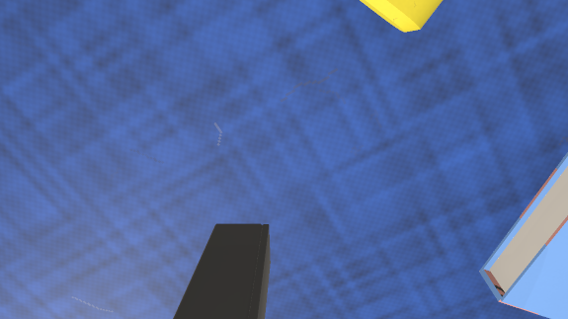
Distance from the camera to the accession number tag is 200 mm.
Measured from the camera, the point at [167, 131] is 114 mm away.
